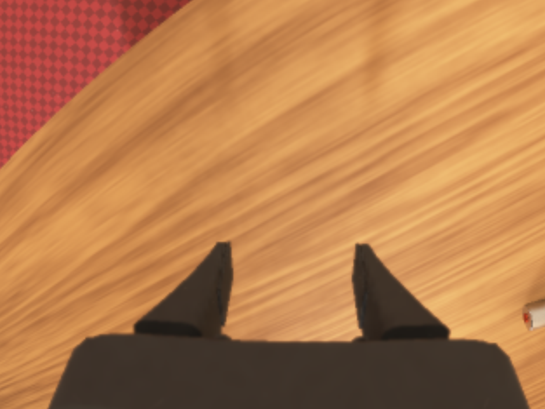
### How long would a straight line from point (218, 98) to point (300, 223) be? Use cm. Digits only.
6

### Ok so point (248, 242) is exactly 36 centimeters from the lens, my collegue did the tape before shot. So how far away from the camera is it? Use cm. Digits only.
36

